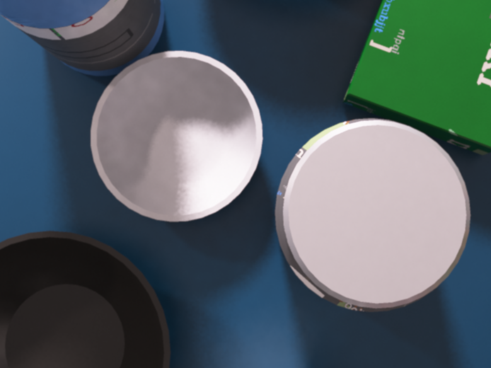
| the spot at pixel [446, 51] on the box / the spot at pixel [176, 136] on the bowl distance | 14.6 cm. |
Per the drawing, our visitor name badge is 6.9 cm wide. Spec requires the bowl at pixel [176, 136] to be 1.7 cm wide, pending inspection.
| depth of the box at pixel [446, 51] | 42.2 cm. |
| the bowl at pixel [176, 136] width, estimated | 8.6 cm. |
